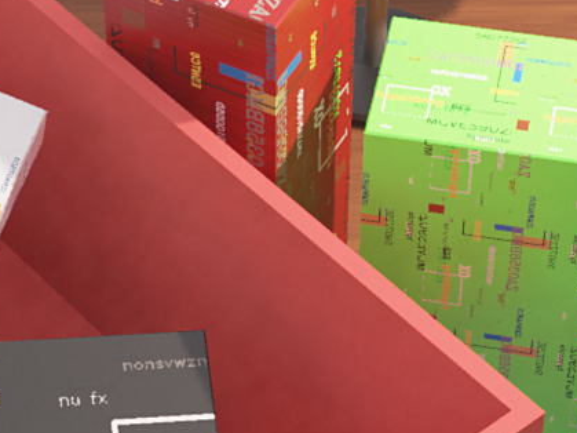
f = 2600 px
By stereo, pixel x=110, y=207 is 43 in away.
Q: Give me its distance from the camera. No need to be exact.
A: 43 in
